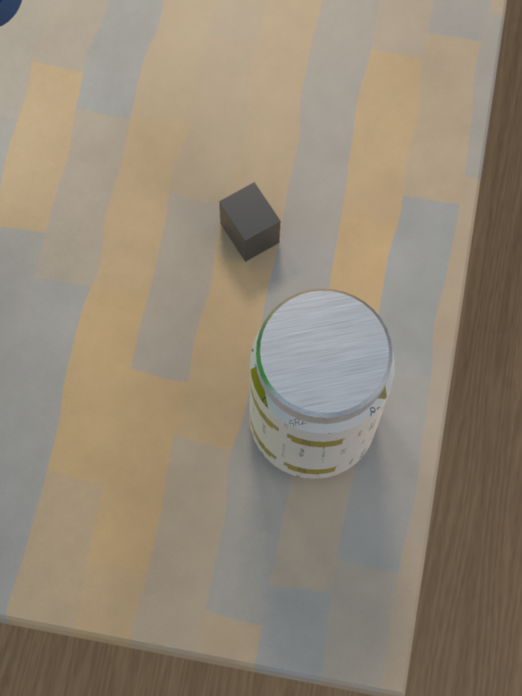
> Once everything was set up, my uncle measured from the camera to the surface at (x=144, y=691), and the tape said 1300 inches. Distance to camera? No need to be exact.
It looks closer to 52 inches, so I'd double-check that 1300 inches.
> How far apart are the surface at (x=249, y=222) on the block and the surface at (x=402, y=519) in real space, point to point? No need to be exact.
Roughly 8 inches.
